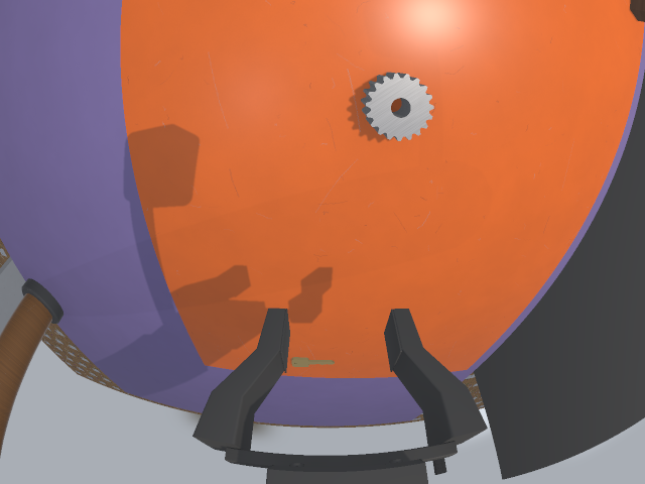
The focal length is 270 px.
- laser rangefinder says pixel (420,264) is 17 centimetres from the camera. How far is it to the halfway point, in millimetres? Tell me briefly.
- Going by the figure you gave, it's 85 millimetres.
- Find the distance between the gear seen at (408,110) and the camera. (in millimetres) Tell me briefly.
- Seen from the camera, the gear seen at (408,110) lies at a depth of 100 millimetres.
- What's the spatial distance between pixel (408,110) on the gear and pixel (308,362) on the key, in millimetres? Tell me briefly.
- Between pixel (408,110) on the gear and pixel (308,362) on the key, the distance is 233 millimetres.
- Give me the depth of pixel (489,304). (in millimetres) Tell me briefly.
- Pixel (489,304) sits 203 millimetres from the camera.
